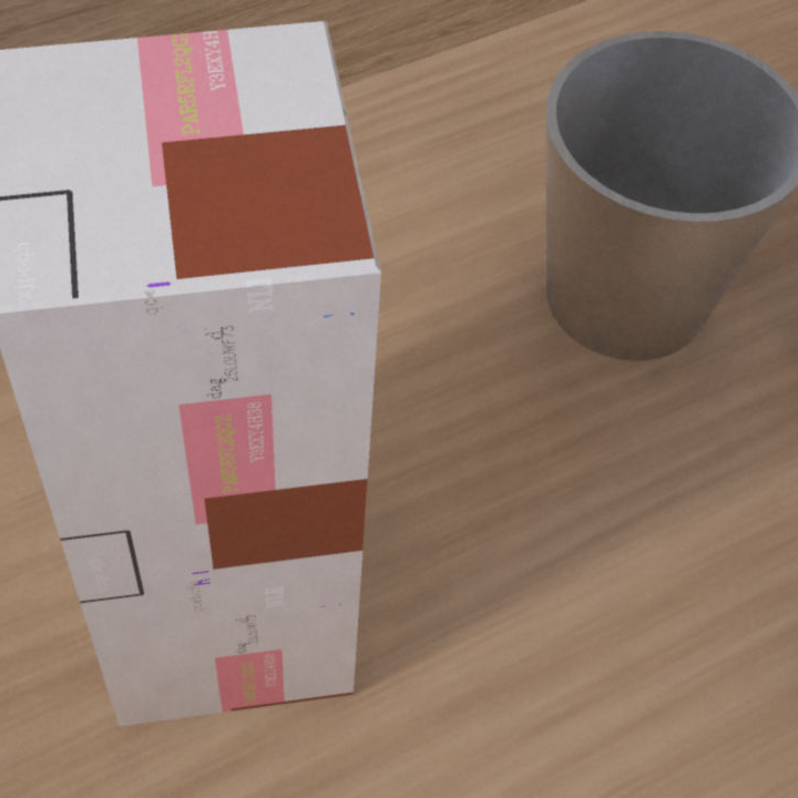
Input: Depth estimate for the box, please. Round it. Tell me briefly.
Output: The box has a depth from the camera of 25 cm.
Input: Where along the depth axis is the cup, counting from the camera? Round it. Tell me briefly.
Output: The cup is at a depth of 46 cm.
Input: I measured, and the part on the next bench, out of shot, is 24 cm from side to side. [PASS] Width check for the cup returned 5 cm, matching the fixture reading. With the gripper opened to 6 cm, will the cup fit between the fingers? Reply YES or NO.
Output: YES
